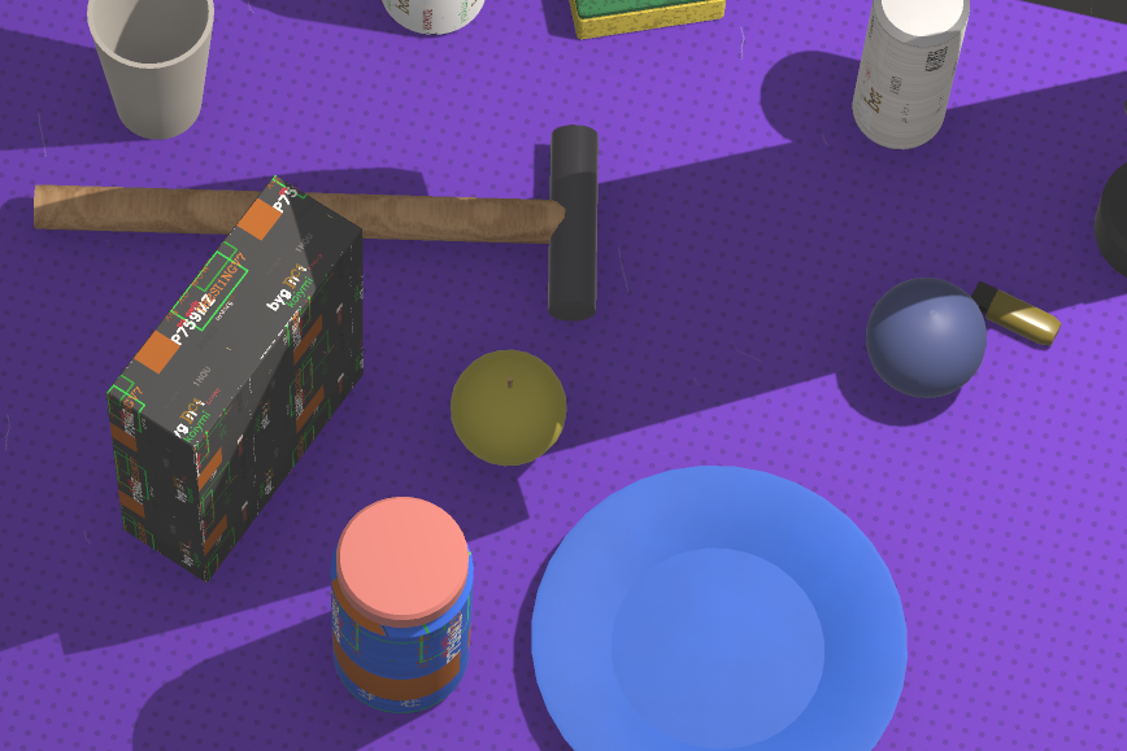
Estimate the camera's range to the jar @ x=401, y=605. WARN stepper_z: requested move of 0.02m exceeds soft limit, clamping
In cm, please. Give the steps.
Physical size ≈ 7.2 cm
Edges: (331, 605), (471, 605)
Size in pixels = 471 - 331 = 140 px
Focal length ≈ 4710 px
Distance = focal length · physical size / size in pixels = 4710 · 7.2 / 140 = 242.2 cm
